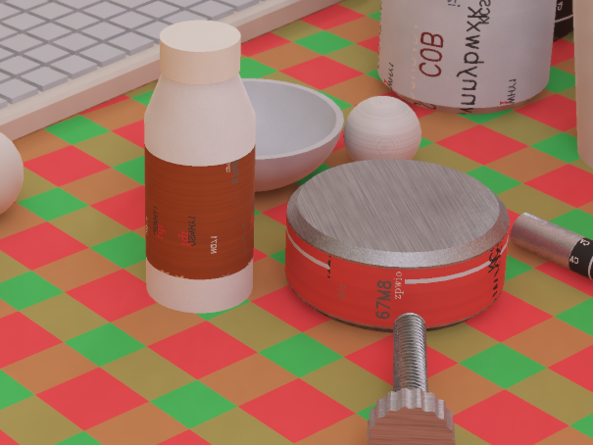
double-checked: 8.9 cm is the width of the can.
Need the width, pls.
8.9 cm
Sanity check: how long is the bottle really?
about 12.1 cm
